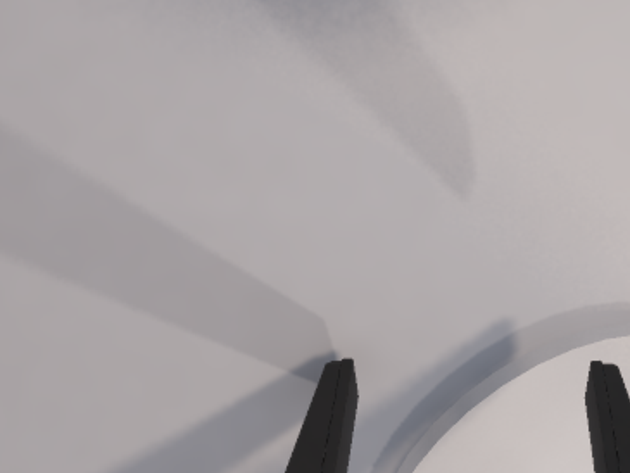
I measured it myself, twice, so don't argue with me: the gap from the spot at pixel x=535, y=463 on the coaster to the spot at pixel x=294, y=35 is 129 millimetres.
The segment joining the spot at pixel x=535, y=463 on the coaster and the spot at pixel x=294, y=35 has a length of 129 millimetres.
